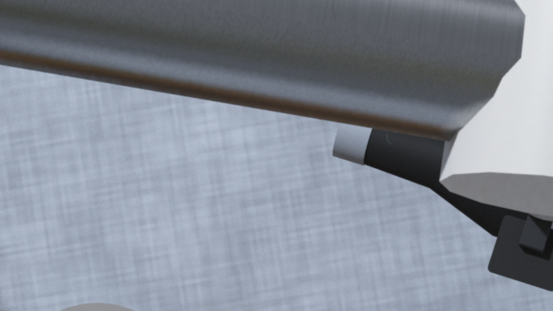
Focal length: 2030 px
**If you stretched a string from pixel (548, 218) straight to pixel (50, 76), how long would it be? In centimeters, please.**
46.3 centimeters.

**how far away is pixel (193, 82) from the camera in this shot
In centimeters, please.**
74.4 centimeters.

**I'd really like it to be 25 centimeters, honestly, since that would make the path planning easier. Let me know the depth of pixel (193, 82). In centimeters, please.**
74.4 centimeters.

